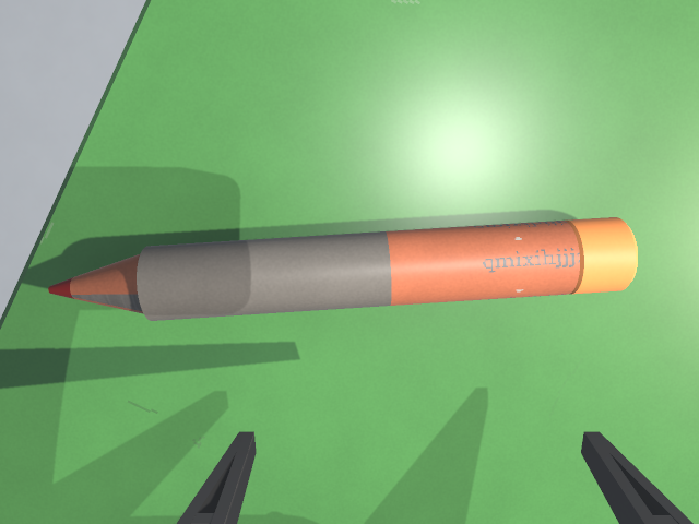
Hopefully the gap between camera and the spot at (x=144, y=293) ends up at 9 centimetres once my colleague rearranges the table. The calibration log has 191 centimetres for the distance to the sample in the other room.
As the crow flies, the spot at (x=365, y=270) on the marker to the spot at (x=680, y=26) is 10 centimetres.
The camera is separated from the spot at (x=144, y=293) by 12 centimetres.
